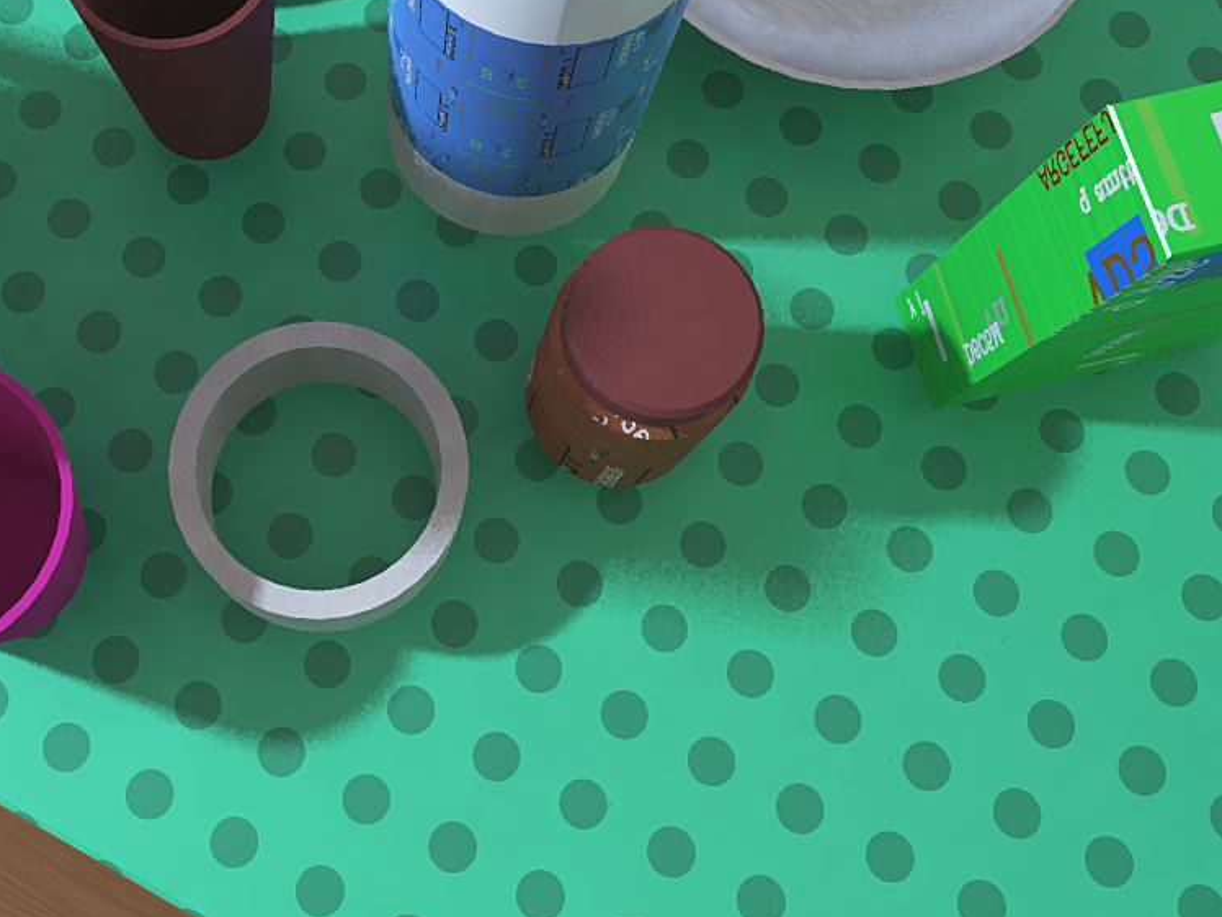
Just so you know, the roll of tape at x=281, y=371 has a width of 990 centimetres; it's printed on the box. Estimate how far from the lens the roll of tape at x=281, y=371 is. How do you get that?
990 centimetres can't be right, so I'll go by the picture.
Physical size ≈ 9.4 cm
Endpoints: (214, 366), (428, 581)
Apparent size = √((428 - 214)² + (581 - 366)²) = 303 px
Focal length ≈ 1580 px
Depth = focal length · physical size / apparent size = 1580 · 9.4 / 303 = 49.0 cm
